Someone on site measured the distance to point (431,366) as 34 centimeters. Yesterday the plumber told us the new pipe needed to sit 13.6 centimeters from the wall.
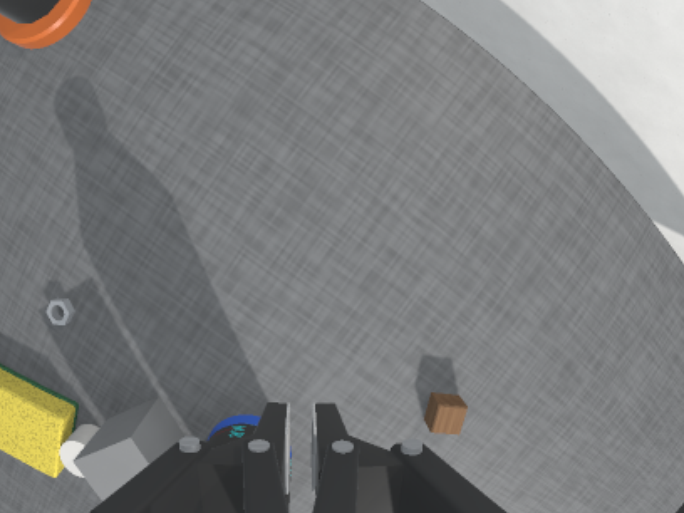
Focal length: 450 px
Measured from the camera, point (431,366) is 34 centimeters away.
